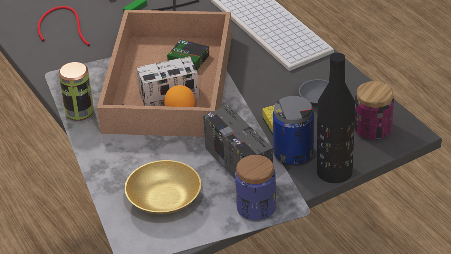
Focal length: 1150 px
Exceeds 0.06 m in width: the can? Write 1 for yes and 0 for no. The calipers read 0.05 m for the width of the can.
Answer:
0
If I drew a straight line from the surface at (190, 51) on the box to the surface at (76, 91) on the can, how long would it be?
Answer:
Straight line: 0.25 m.
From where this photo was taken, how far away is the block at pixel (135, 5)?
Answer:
The camera is 2.24 m from the block at pixel (135, 5).
